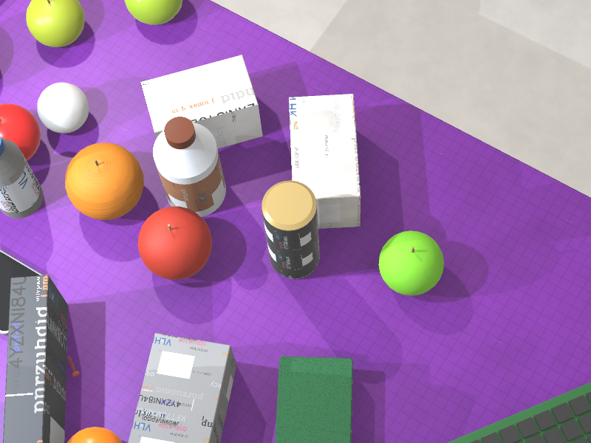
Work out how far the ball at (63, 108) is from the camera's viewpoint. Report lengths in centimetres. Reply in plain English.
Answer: The camera is separated from the ball at (63, 108) by 122.1 centimeters.
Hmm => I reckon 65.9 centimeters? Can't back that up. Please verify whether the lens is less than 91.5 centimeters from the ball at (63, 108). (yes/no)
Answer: No.
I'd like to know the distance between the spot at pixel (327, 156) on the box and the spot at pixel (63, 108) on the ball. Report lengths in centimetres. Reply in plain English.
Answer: Measured point to point, the spot at pixel (327, 156) on the box and the spot at pixel (63, 108) on the ball are 30 centimeters apart.
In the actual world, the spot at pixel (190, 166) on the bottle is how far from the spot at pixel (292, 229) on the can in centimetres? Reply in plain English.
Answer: The distance from the spot at pixel (190, 166) on the bottle to the spot at pixel (292, 229) on the can is 13.5 centimeters.
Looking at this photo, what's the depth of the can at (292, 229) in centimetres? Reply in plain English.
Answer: The depth of the can at (292, 229) is 106.3 centimeters.
